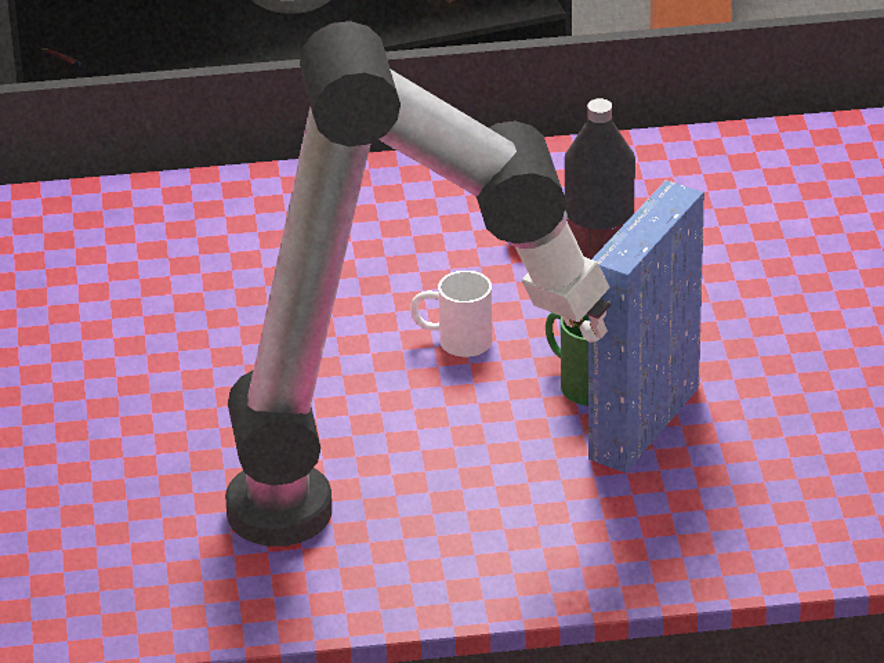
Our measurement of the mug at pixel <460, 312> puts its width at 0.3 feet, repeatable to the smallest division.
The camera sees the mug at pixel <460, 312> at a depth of 13.2 feet.
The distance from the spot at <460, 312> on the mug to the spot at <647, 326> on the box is 0.9 feet.
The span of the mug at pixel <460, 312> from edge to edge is 0.3 feet.
